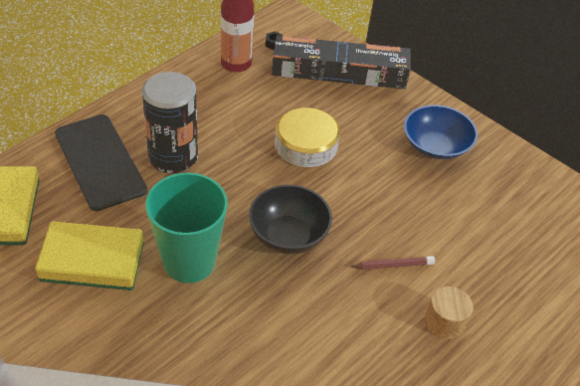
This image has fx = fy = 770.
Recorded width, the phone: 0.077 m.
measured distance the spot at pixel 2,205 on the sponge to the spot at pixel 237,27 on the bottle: 0.408 m.
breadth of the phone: 0.077 m.
